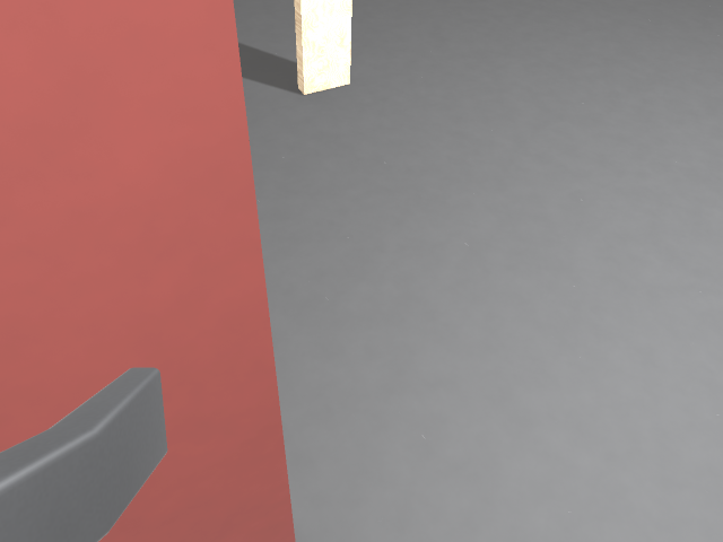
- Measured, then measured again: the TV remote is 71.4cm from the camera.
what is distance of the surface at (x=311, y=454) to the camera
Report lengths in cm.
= 106.8
